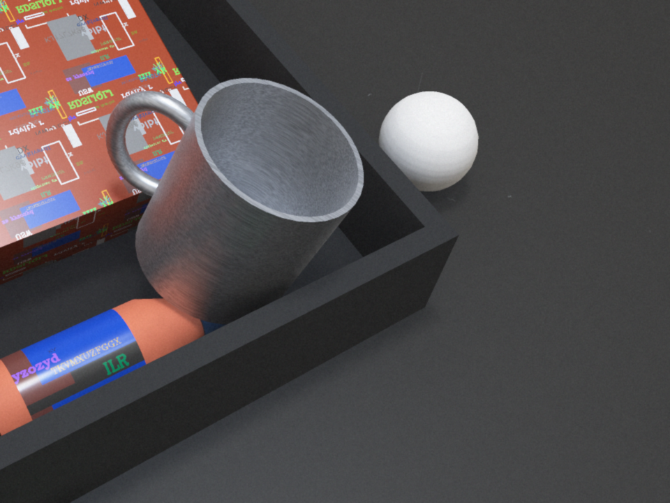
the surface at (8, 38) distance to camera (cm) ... 47
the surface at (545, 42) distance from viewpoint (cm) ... 71
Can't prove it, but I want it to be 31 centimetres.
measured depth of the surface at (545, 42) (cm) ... 71
